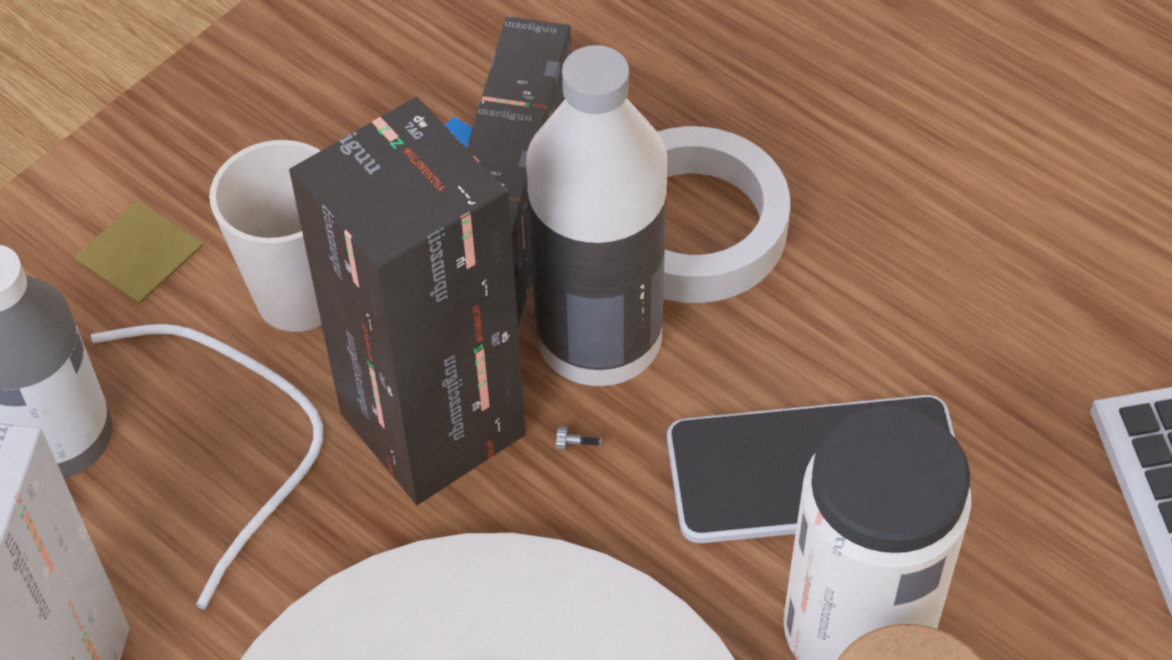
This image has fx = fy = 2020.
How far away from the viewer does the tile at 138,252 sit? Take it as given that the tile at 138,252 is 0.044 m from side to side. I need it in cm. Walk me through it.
Actual span = 4.4 cm (as stated)
Edge pixels: (106, 281), (170, 222)
Apparent span = √((170 - 106)² + (281 - 222)²) = 87 px
Depth = focal length × actual span / apparent span = 2020 × 4.4 / 87 = 102.2 cm
